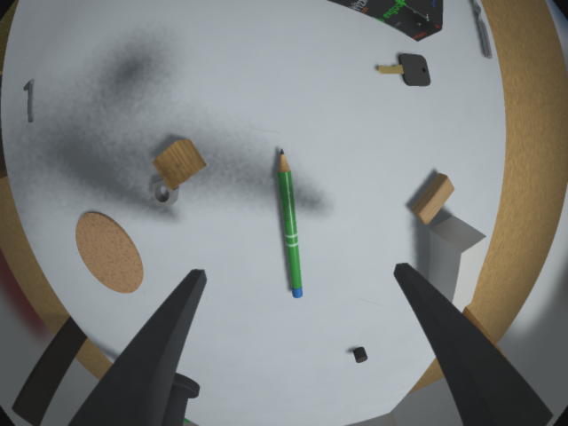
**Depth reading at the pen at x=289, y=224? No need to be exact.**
~6 inches

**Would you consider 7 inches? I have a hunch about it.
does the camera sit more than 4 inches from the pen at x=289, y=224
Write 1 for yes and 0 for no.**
1

